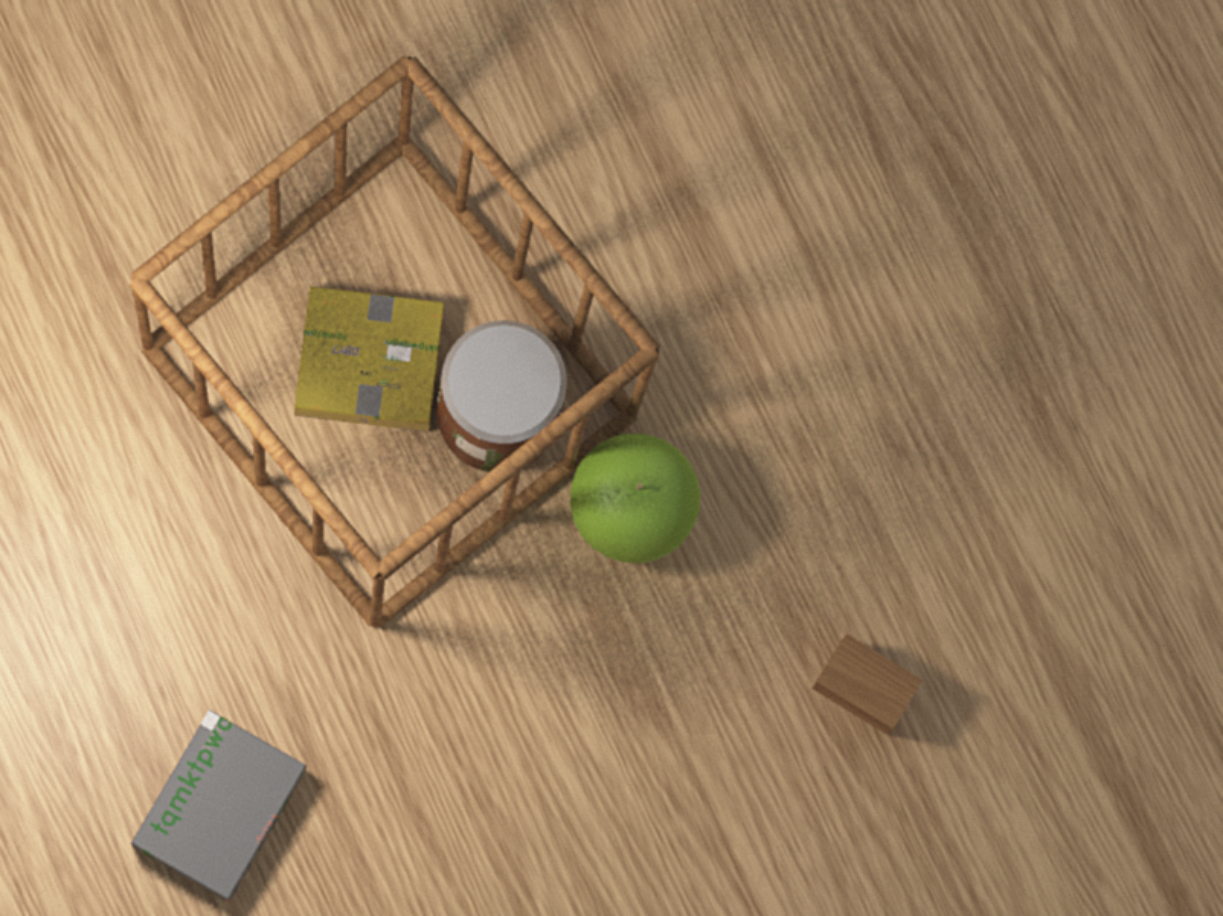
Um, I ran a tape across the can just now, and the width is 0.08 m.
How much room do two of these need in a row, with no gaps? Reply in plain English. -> It works out to 0.16 m.
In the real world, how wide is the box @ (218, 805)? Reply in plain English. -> 0.06 m wide.
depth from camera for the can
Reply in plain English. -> That's 2.59 m.
